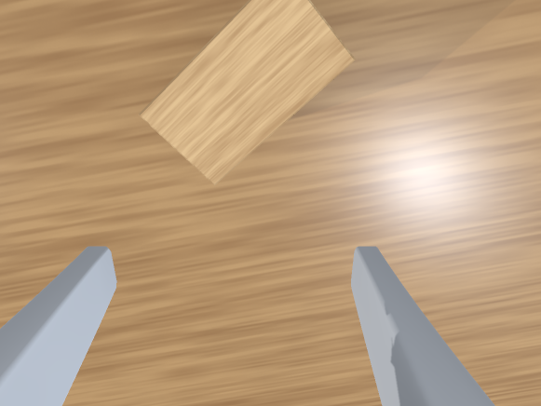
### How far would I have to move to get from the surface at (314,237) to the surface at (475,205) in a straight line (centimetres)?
11.1 cm

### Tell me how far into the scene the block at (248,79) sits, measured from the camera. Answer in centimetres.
16.8 cm

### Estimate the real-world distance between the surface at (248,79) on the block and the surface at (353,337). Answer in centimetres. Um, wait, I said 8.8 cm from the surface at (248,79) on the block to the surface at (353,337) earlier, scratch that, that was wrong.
23.6 cm

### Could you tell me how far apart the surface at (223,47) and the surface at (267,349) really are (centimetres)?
24.5 cm

